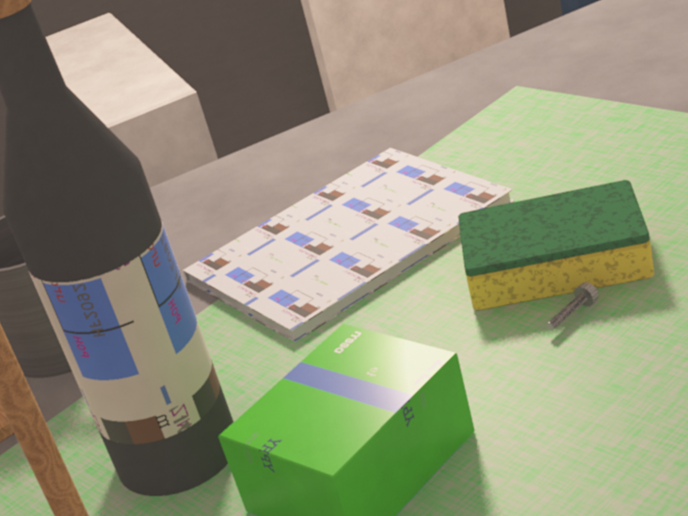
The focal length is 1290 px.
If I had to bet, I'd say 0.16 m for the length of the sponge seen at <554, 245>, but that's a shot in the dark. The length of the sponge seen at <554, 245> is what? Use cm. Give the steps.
Distance from the camera ≈ 80.3 cm
Opposite edges: (464, 262), (647, 227)
Apparent span = √((647 - 464)² + (262 - 227)²) = 186 px
Actual span = distance from the camera × apparent span / focal length = 80.3 × 186 / 1290 = 11.6 cm
